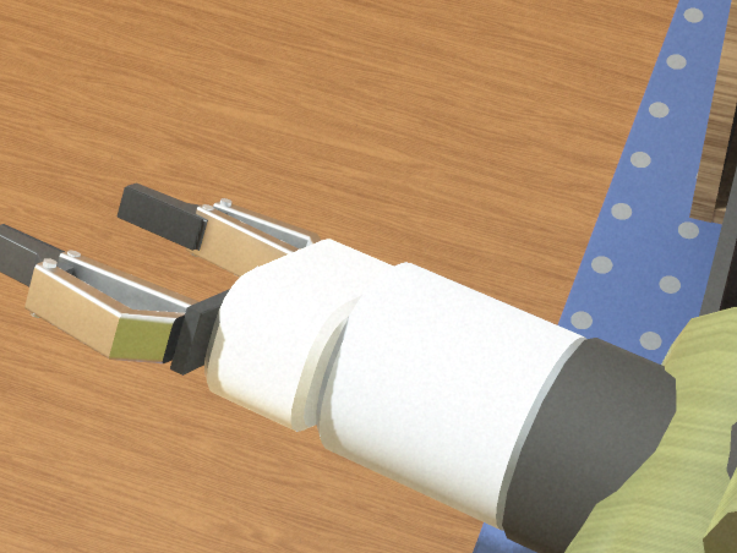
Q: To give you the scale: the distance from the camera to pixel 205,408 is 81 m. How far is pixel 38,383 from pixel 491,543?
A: 44.8 inches.
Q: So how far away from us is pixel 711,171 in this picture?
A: 42.4 inches.
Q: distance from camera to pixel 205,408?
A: About 81.1 inches, going by the photo. Is 81 m a typo?
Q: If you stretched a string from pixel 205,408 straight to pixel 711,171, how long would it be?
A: 41.6 inches.
